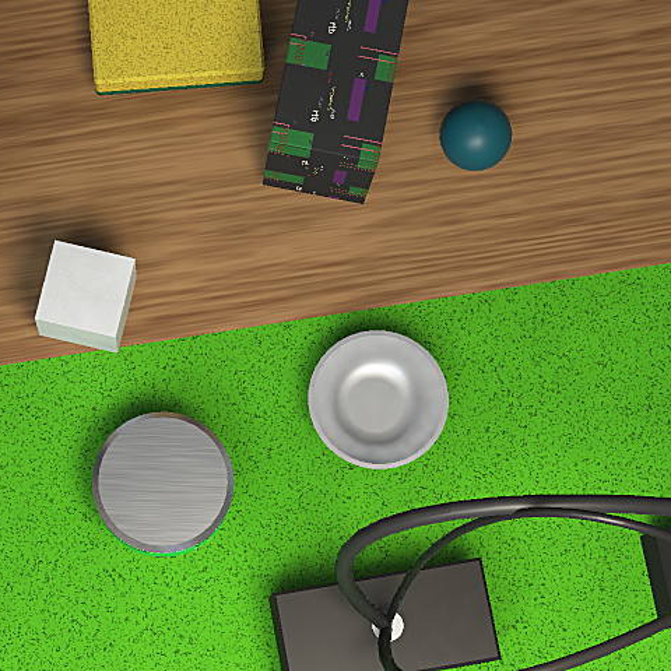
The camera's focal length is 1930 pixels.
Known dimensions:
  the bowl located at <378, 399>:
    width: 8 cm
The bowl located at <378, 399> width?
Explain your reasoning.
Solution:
Real size ≈ 8.0 cm, as given
No estimate is needed, so the answer is 8.0 cm.
